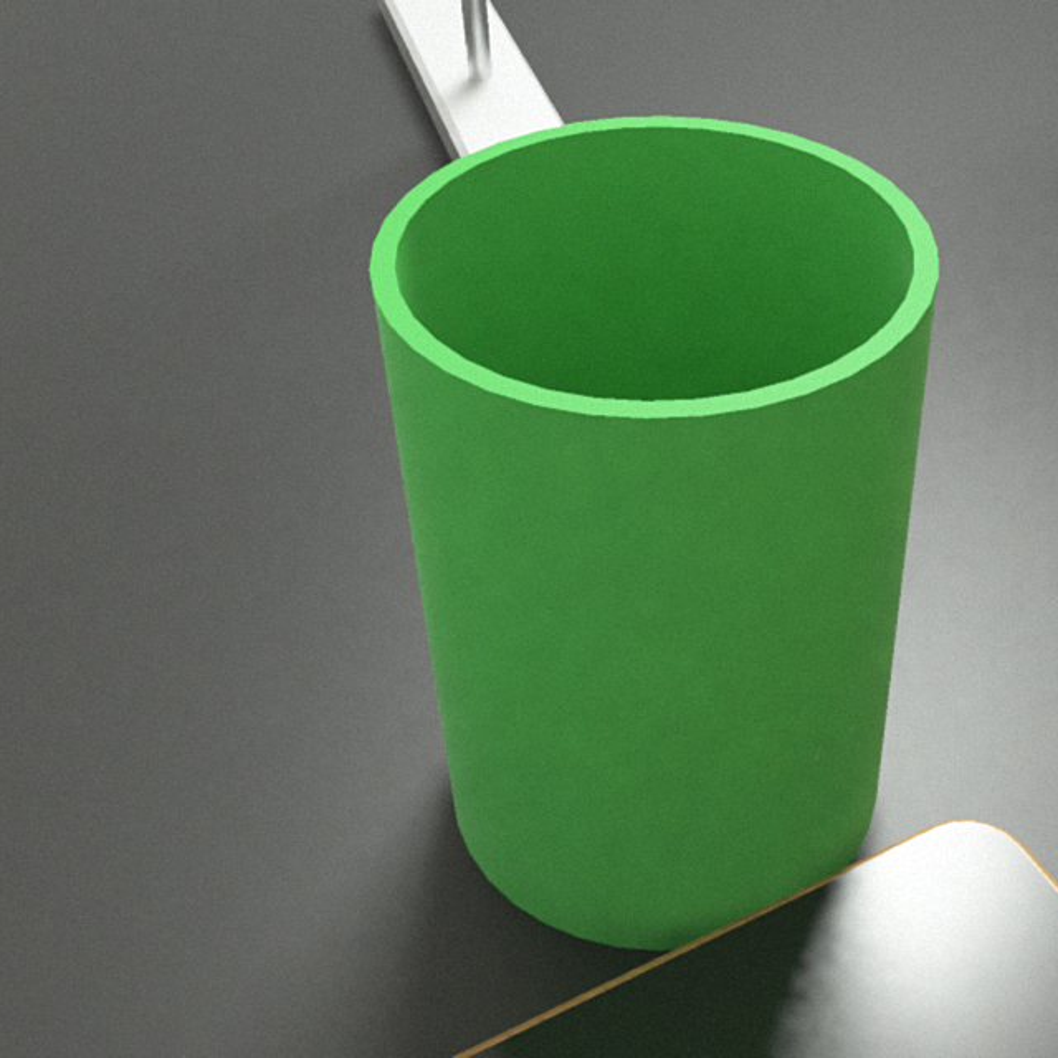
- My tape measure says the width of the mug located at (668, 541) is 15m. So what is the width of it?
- About 0.067m, going by the photo. Is 15m a typo?
